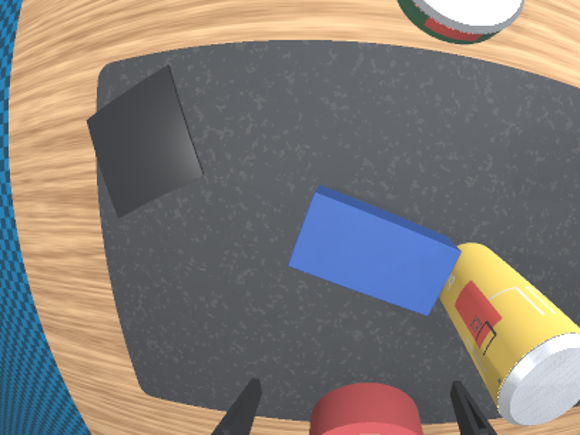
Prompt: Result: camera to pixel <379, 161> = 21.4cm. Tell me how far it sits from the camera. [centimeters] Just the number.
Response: 21.4

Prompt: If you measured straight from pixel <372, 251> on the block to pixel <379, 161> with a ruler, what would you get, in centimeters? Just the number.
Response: 6.3

